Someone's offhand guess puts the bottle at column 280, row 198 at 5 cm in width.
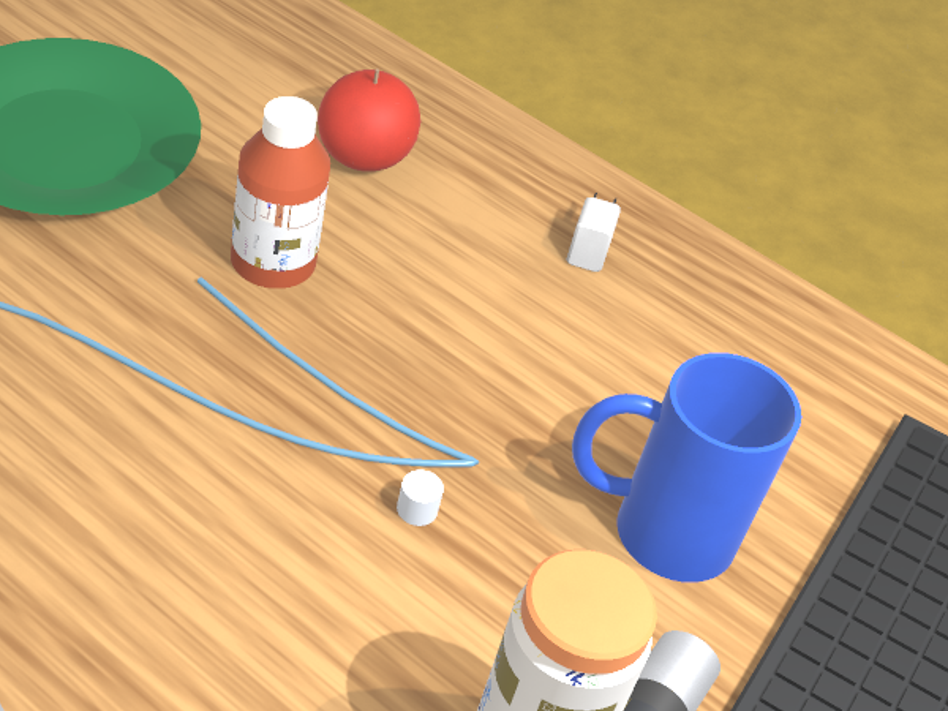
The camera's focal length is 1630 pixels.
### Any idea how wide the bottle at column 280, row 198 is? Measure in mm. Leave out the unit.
51

